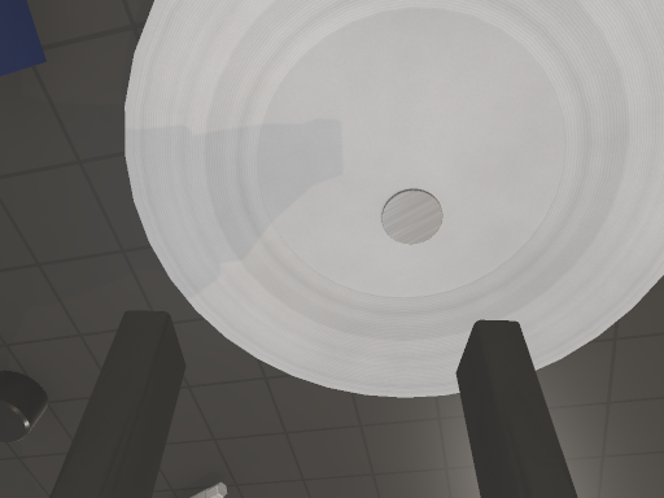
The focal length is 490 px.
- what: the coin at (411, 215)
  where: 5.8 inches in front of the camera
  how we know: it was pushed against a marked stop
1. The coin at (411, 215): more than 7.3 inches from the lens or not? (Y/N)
N
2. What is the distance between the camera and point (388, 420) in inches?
7.9 inches
